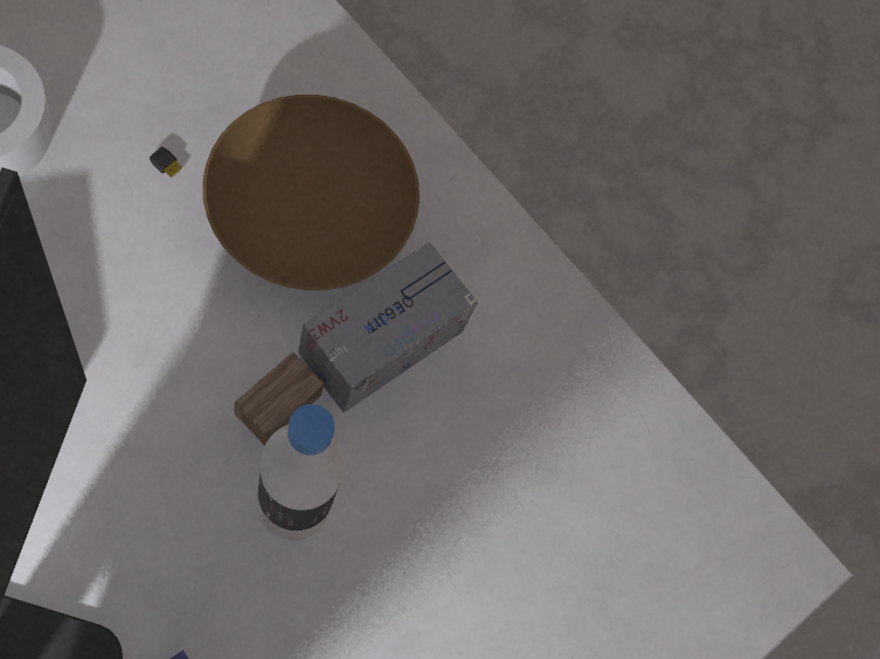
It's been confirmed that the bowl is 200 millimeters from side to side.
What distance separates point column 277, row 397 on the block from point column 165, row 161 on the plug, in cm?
26.5 centimeters
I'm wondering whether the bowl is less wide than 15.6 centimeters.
No
